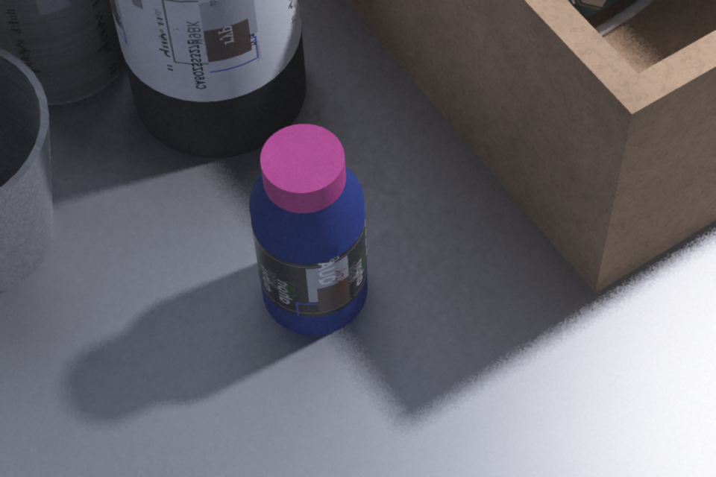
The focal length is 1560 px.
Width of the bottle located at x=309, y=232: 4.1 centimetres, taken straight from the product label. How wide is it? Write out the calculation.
Actual span = 4.1 cm, as given
No estimate is needed, so the answer is 4.1 cm.
